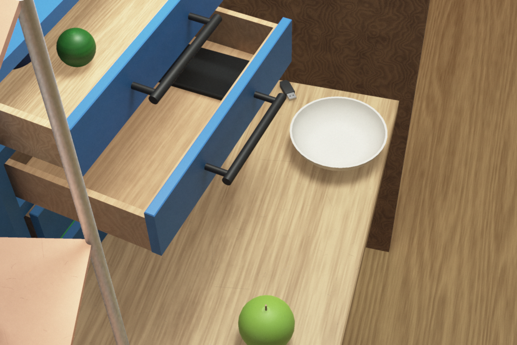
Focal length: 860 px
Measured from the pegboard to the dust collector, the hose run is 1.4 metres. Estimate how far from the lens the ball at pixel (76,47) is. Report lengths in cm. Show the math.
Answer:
True span ≈ 4.2 cm
Endpoints: (61, 33), (90, 61)
Span in pixels = √((90 - 61)² + (61 - 33)²) = 40 px
Depth = focal length · true span / span in pixels = 860 · 4.2 / 40 = 90.3 cm
